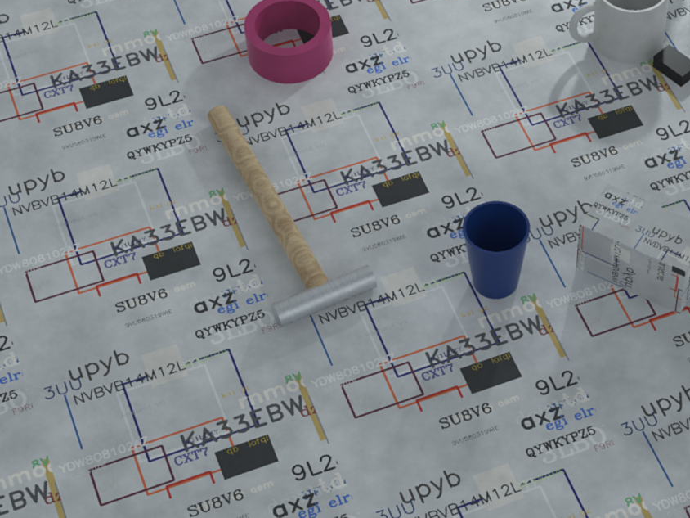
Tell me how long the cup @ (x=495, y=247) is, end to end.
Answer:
Around 10 centimetres.
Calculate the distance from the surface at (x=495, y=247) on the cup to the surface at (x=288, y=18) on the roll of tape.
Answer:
Around 42 centimetres.
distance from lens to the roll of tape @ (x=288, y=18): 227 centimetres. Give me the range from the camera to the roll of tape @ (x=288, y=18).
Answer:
227 centimetres.
